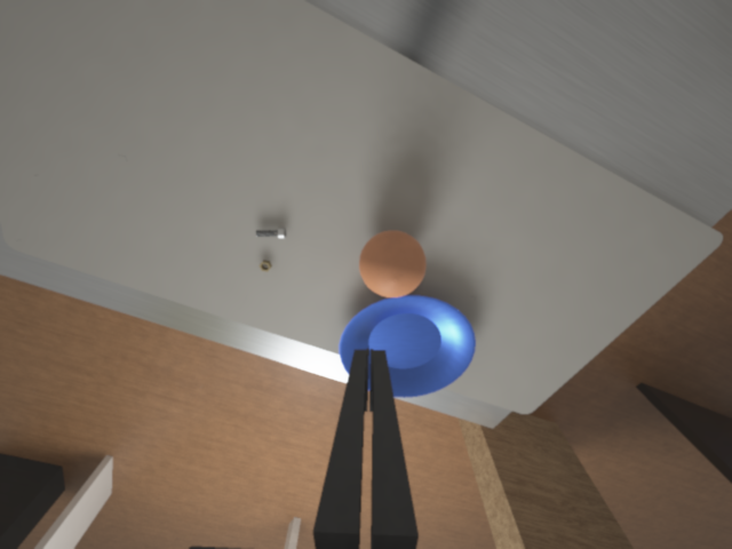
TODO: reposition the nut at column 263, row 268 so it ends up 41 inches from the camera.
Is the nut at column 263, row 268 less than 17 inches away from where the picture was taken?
Yes.
